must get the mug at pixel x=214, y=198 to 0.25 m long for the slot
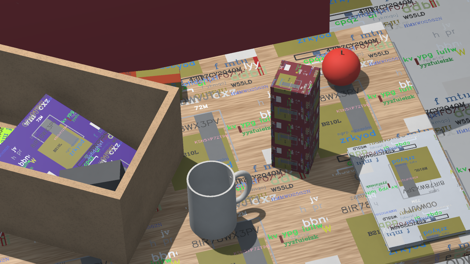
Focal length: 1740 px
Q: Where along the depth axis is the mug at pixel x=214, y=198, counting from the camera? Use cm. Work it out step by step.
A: True span ≈ 13.1 cm
Opposite edges: (199, 236), (225, 164)
Span in the image = √((225 − 199)² + (236 − 164)²) = 77 px
Distance from the camera = focal length × true span / span in the image = 1740 × 13.1 / 77 = 296.0 cm
